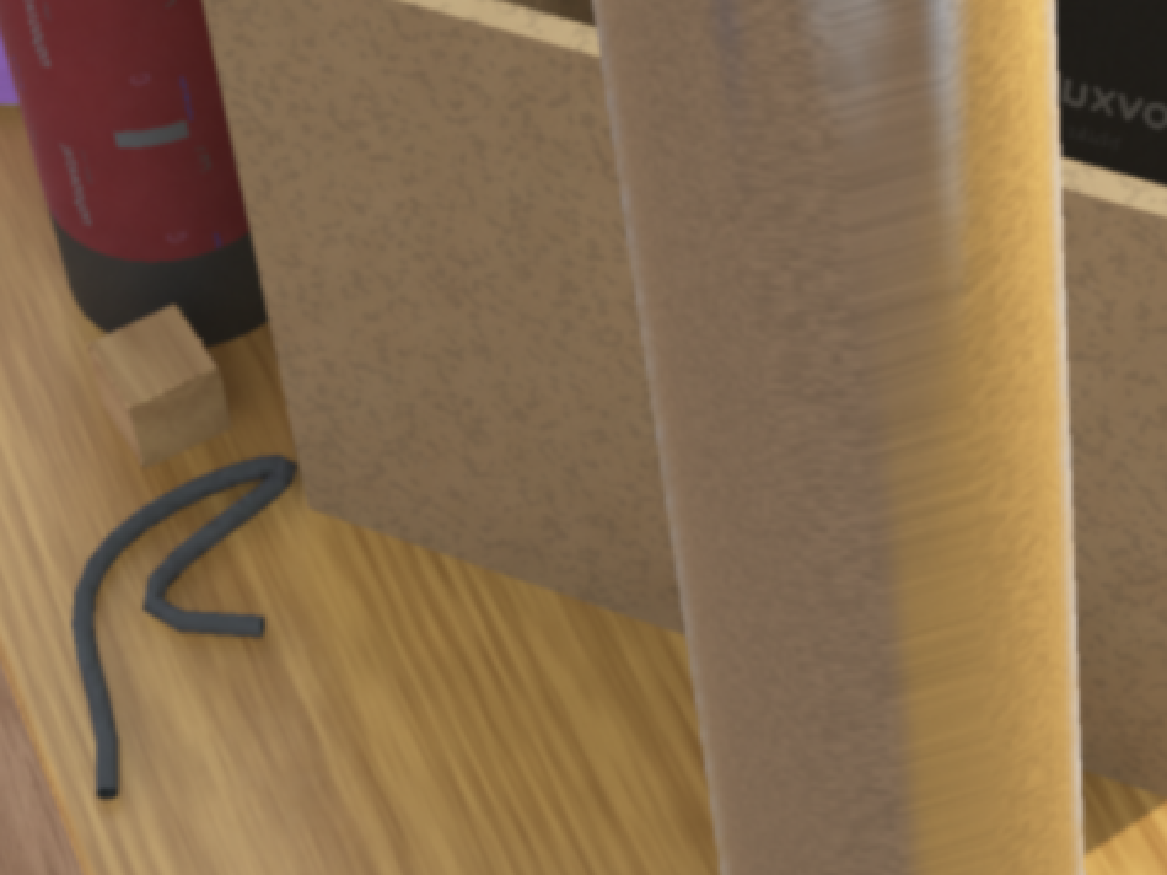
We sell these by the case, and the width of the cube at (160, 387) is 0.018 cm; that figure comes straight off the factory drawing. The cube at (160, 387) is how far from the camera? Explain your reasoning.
0.018 cm can't be right, so I'll go by the picture.
Physical size: about 3.3 cm
Edges: (108, 410), (213, 361)
Size in the image = sqrt((213 - 108)^2 + (410 - 361)^2) = 116 px
Focal length: about 3590 px
Depth = focal length * physical size / size in the image = 3590 * 3.3 / 116 = 102.1 cm
